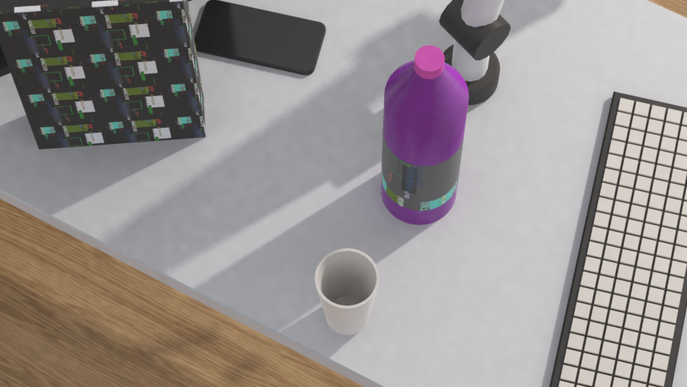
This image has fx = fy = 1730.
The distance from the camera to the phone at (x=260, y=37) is 7 feet.
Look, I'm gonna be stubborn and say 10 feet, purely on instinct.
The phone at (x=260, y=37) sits 7 feet from the camera.
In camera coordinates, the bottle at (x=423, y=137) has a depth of 6 feet.
